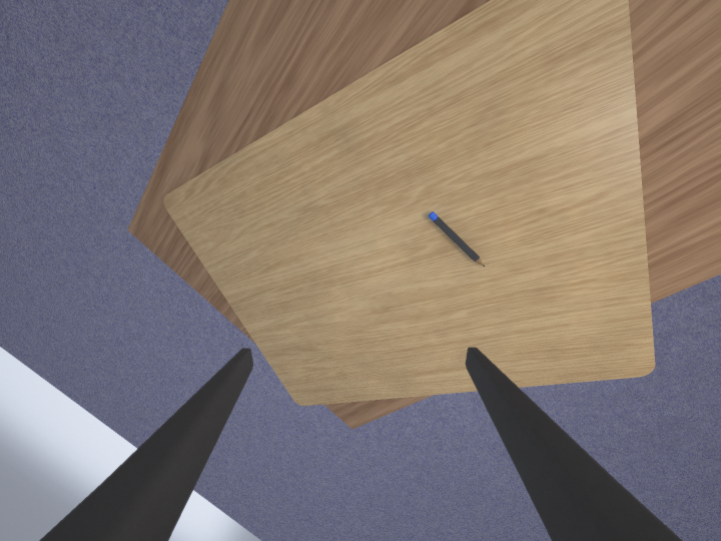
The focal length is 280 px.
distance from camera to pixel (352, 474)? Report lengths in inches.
roughly 92.4 inches
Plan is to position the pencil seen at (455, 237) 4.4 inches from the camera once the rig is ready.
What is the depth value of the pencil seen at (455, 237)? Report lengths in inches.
roughly 12 inches
